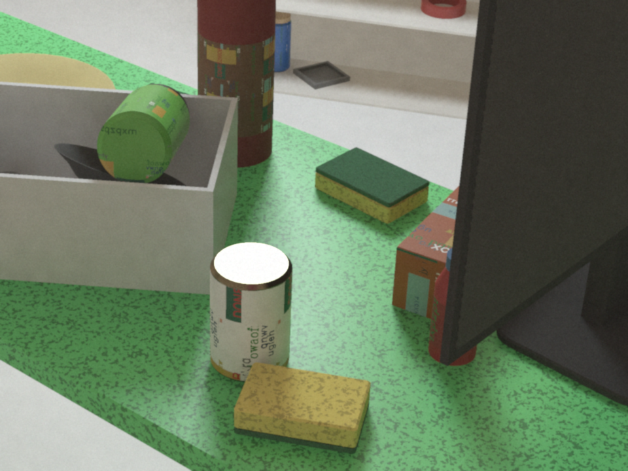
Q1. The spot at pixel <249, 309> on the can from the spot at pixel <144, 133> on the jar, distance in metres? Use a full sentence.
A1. Measured point to point, the spot at pixel <249, 309> on the can and the spot at pixel <144, 133> on the jar are 0.23 meters apart.

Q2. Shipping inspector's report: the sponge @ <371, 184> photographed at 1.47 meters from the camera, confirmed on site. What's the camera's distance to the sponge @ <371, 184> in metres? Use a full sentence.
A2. The camera sees the sponge @ <371, 184> at a depth of 1.47 meters.

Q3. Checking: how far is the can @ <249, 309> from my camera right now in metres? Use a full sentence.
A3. The distance between the lens and the can @ <249, 309> is 1.17 meters.

